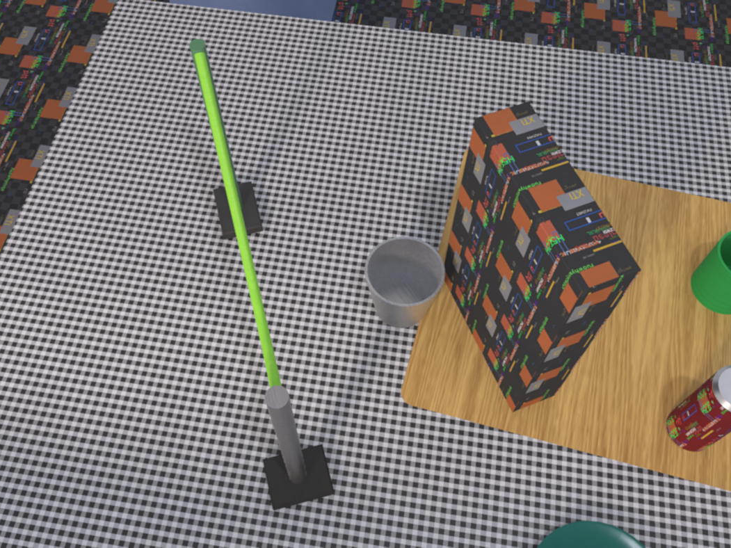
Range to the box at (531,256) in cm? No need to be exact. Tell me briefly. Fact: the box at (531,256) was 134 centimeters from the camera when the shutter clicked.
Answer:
It's 134 centimeters, as stated.
